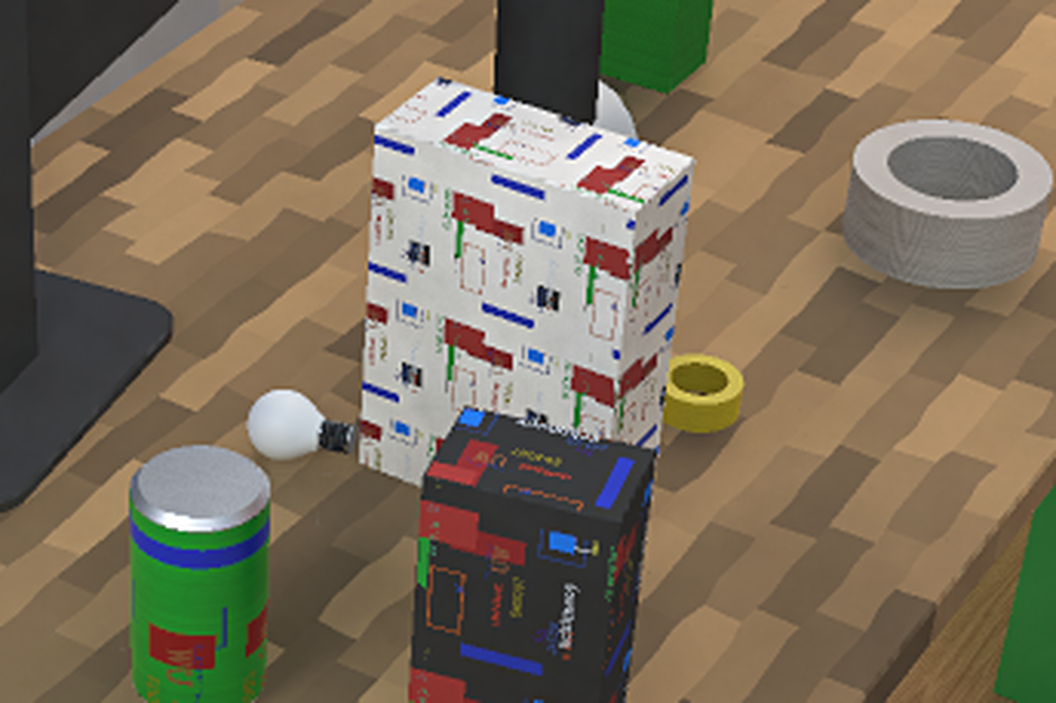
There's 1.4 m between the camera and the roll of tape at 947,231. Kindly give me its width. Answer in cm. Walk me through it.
Depth: about 140.0 cm, as given
Endpoints: (848, 184), (1041, 223)
Apparent span = sqrt((1041 - 848)^2 + (223 - 184)^2) = 197 px
Focal length: about 2930 px
Real span = depth * apparent span / focal length = 140.0 * 197 / 2930 = 9.4 cm
